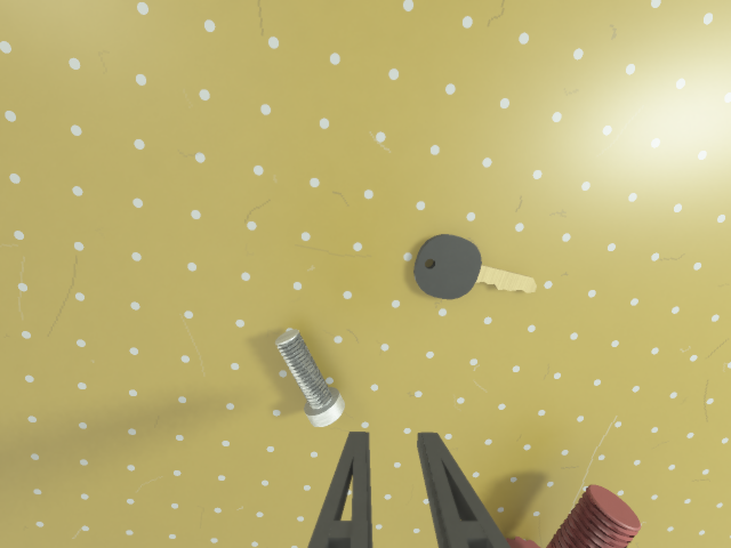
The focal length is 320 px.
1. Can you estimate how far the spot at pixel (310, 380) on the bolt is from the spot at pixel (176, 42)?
4.8 inches.
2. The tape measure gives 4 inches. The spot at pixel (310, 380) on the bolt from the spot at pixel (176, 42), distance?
4 inches.
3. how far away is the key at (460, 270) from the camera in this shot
4.1 inches.
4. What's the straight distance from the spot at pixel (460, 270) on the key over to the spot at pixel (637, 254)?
2.4 inches.
